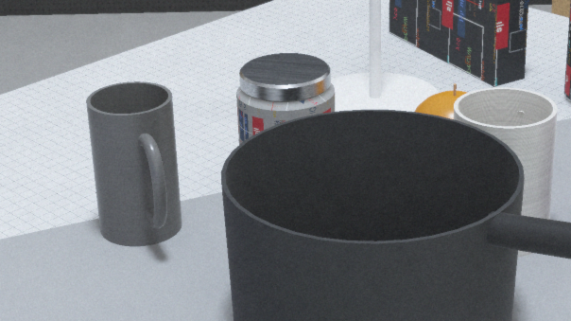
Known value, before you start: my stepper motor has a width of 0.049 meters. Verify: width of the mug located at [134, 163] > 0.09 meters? No
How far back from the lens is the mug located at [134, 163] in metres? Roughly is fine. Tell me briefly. 0.99 meters from the camera.
